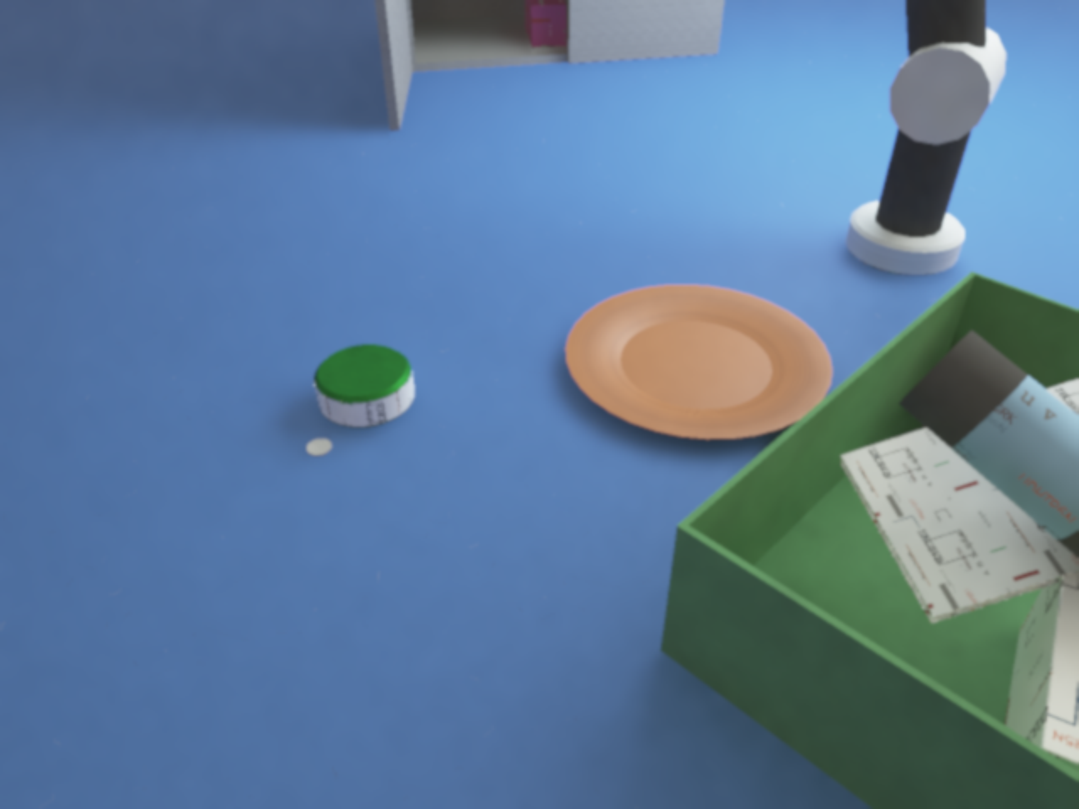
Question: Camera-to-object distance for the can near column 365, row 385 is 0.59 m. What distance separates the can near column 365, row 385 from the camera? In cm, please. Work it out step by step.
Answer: Depth = 59.0 cm (from the question)
There's nothing to calculate: the depth is 59.0 cm.
